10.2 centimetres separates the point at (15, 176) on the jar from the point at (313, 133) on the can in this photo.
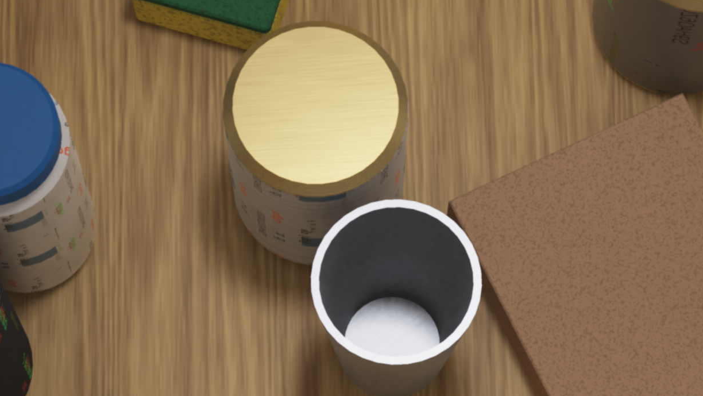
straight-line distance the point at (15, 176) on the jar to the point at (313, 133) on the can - 10.2 centimetres
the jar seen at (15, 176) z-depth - 85 centimetres
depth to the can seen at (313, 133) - 88.1 centimetres
